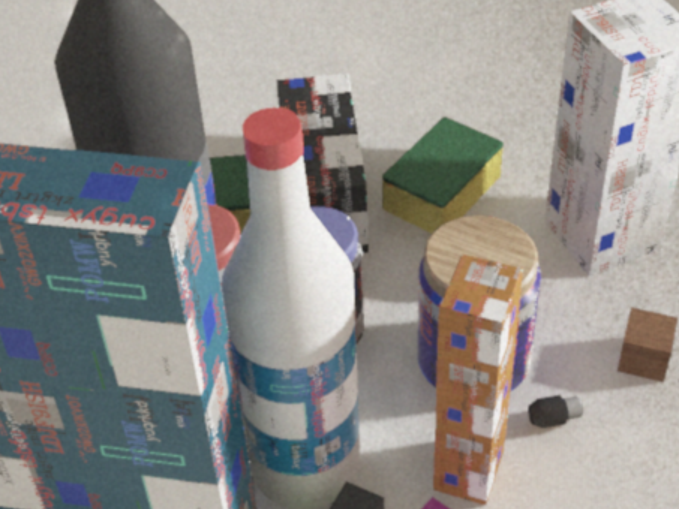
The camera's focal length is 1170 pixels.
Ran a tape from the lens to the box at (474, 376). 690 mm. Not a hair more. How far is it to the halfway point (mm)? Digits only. 345
